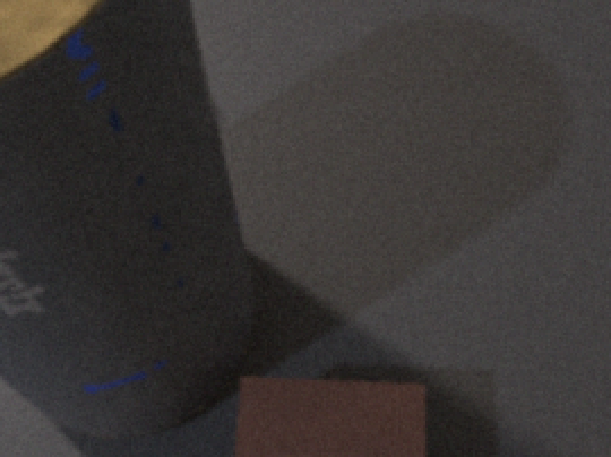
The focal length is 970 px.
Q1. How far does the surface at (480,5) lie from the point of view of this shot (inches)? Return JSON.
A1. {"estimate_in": 9.5}

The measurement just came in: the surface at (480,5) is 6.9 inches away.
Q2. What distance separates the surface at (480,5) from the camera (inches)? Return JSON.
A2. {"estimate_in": 6.9}

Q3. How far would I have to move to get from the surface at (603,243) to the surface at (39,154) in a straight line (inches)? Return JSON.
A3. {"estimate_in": 4.3}

